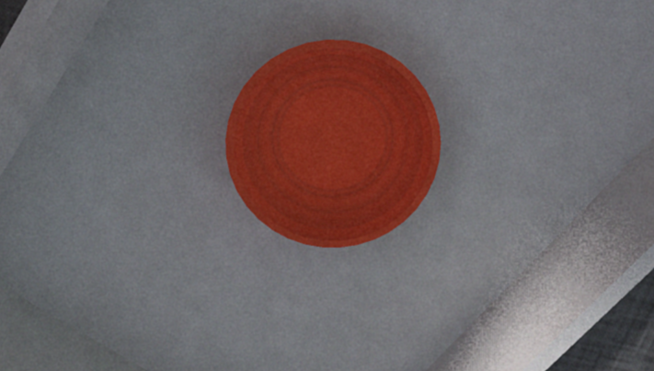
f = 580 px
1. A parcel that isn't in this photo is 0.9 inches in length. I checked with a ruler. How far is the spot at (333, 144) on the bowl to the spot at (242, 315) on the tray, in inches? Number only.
3.6
